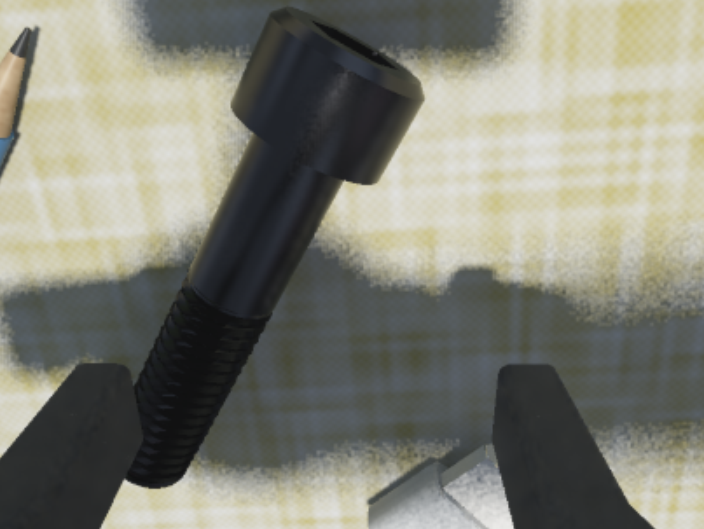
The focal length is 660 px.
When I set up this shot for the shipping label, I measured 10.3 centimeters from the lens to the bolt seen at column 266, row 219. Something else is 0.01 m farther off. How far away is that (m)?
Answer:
0.113 m
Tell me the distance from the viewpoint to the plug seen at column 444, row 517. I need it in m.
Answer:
0.139 m
